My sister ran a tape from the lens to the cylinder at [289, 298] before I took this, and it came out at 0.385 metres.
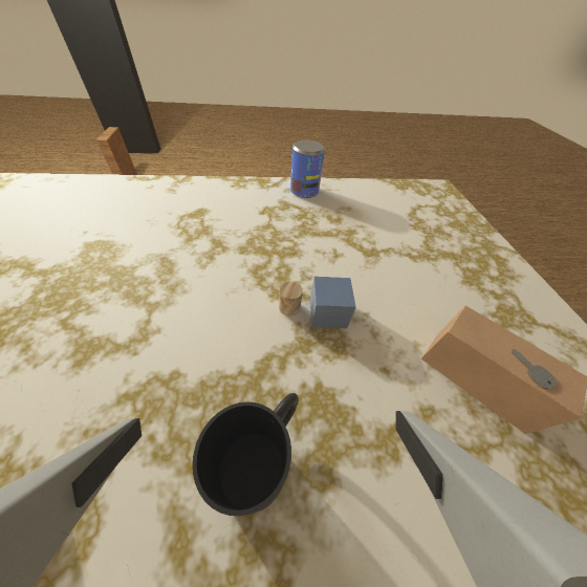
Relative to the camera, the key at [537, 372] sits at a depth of 0.292 metres.
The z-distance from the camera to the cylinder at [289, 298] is 0.385 metres.
